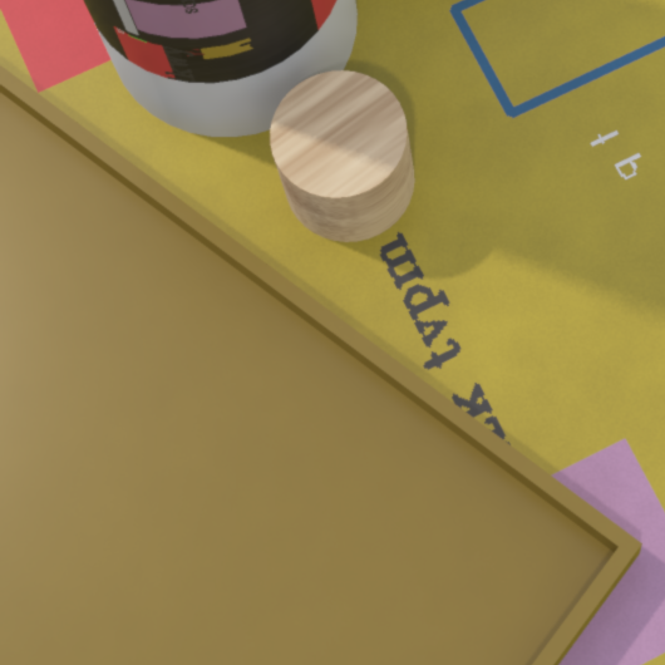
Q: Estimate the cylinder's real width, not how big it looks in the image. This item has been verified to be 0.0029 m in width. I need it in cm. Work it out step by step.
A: 0.0029 m can't be right, so I'll go by the picture.
Depth ≈ 56.8 cm
Edges: (280, 177), (406, 135)
Span in the image = √((406 − 280)² + (177 − 135)²) = 133 px
Focal length ≈ 2060 px
Physical span = depth × span in the image / focal length = 56.8 × 133 / 2060 = 3.7 cm
